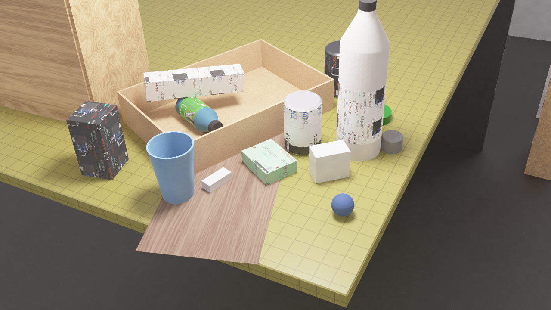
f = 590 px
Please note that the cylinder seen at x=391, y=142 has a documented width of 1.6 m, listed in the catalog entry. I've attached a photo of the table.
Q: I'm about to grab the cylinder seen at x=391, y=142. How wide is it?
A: That 1.6 m doesn't fit this picture. I'd estimate 1.6in.
